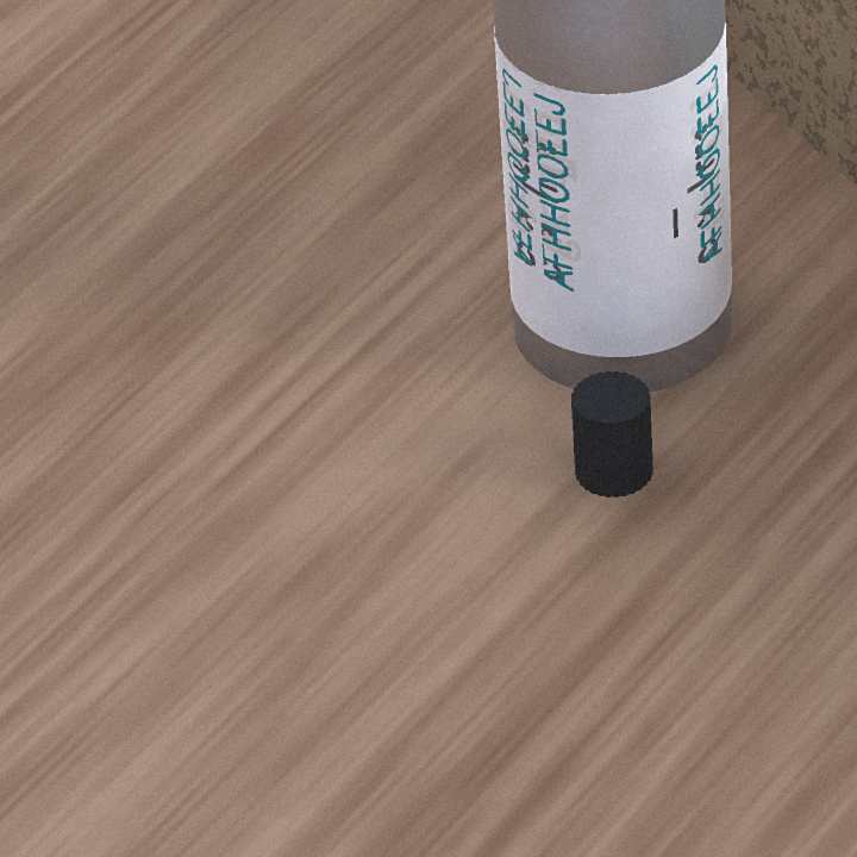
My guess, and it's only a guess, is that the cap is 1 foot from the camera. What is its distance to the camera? 4.8 feet
